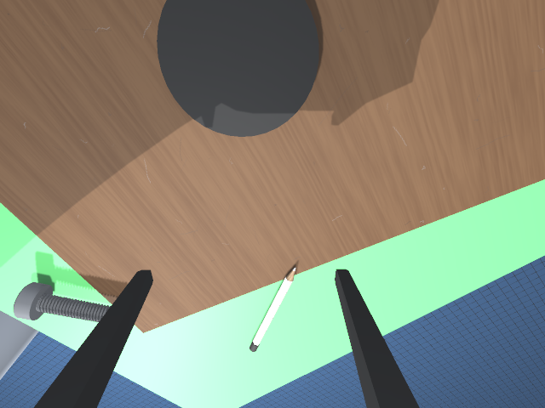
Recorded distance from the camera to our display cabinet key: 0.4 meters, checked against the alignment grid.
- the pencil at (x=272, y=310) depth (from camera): 0.281 meters
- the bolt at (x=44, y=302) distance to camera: 0.262 meters
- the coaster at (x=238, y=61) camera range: 0.182 meters
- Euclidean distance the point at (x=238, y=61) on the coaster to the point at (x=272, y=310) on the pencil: 0.209 meters
